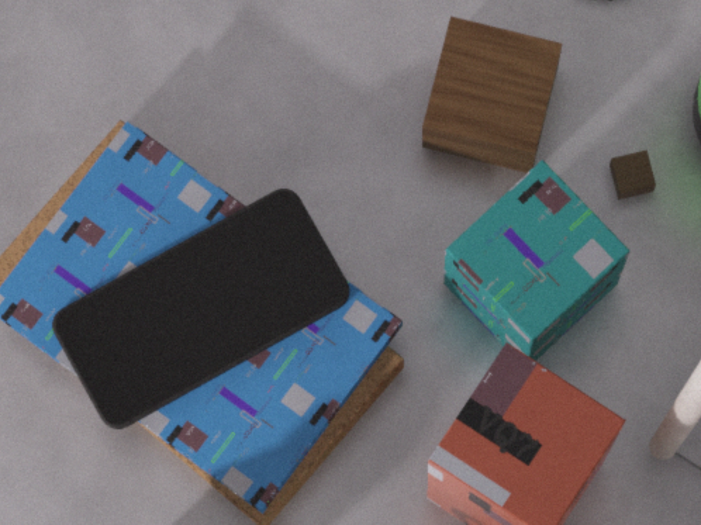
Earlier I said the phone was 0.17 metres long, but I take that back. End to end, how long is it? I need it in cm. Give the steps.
Depth ≈ 189.0 cm
Endpoints: (77, 377), (322, 240)
Size in the image = sqrt((322 - 77)^2 + (377 - 240)^2) = 281 px
Focal length ≈ 3430 px
Physical size = depth * size in the image / focal length = 189.0 * 281 / 3430 = 15.5 cm
